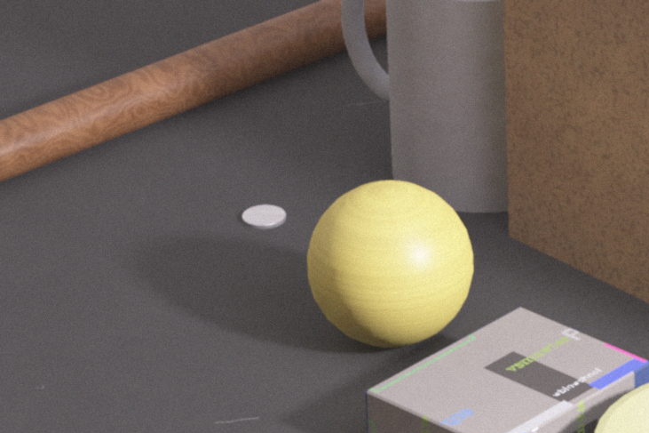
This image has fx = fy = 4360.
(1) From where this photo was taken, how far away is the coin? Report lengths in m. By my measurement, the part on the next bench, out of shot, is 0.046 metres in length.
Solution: 1.86 metres
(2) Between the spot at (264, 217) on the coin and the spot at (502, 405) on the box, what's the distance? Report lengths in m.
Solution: 0.23 metres
